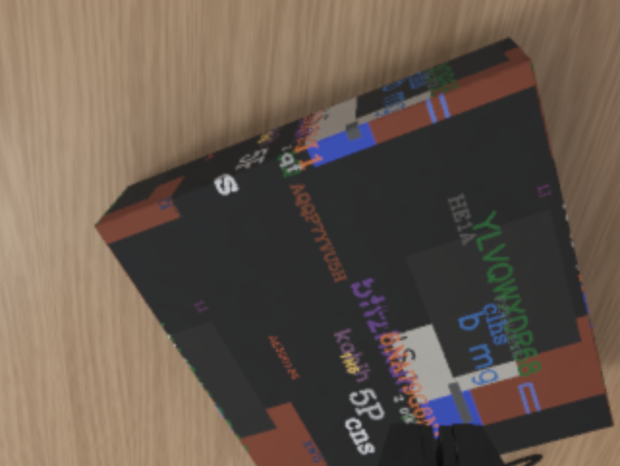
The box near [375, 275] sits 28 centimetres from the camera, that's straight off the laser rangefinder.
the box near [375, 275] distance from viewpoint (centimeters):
28
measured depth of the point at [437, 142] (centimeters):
25.1
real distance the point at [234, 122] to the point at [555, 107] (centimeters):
14.6
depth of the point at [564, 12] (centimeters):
27
